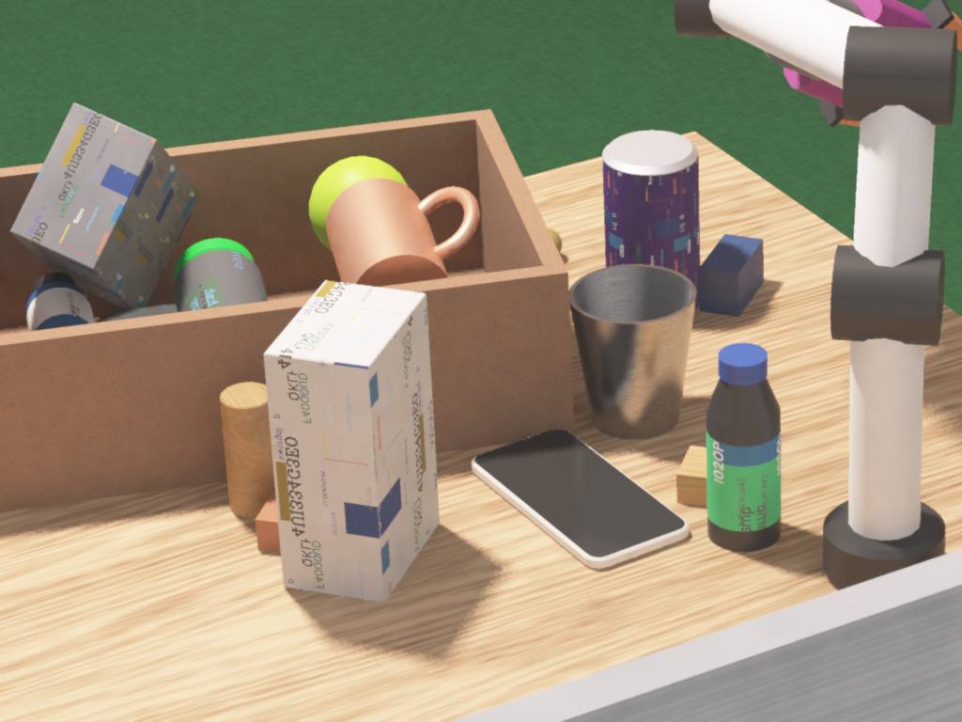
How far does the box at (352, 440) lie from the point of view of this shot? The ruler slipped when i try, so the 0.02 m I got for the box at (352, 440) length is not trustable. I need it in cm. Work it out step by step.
Real size: about 19.3 cm
Edge pixels: (342, 283), (361, 599)
Apparent size = sqrt((361 - 342)^2 + (599 - 283)^2) = 317 px
Focal length: about 3360 px
Distance = focal length * real size / apparent size = 3360 * 19.3 / 317 = 204.6 cm
